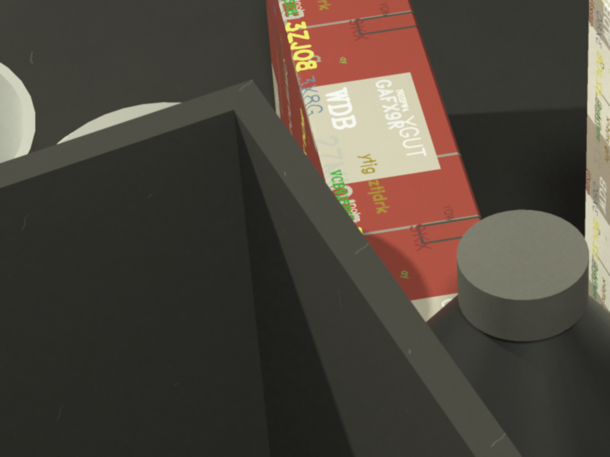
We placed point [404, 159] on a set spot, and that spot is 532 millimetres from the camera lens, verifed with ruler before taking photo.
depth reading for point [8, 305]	384 millimetres
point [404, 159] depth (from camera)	532 millimetres
